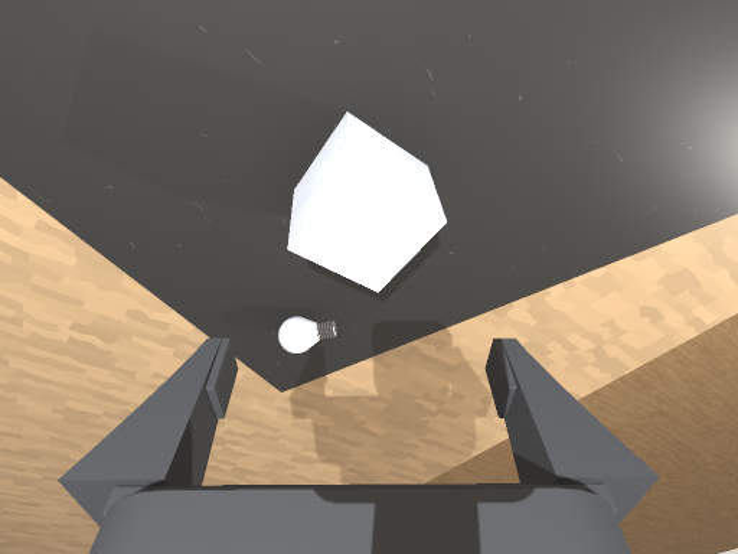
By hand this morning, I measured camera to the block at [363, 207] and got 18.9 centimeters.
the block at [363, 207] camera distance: 18.9 centimeters
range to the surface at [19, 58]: 18.8 centimeters
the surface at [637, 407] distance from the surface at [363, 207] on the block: 170 centimeters
